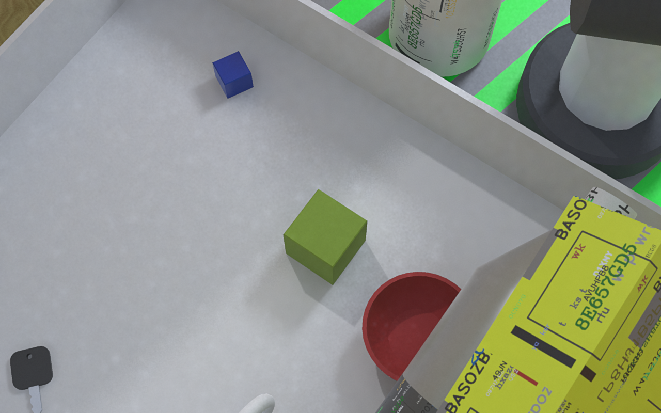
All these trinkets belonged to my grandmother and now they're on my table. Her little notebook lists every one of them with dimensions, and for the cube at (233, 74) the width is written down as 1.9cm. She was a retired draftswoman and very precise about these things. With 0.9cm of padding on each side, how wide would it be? It works out to 3.7cm.
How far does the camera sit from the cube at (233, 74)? That's 53.2cm.
